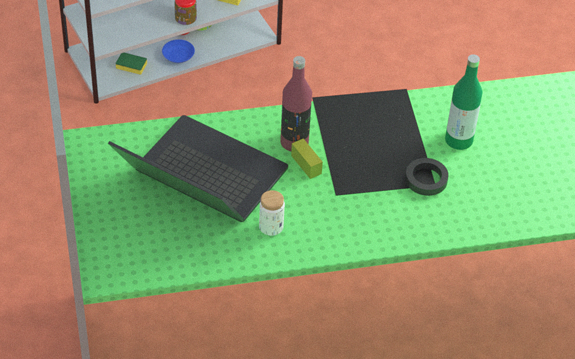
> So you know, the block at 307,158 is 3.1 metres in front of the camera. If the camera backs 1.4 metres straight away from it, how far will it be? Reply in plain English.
It works out to 4.5 metres.
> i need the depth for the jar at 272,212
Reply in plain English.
Depth: 2.95 metres.
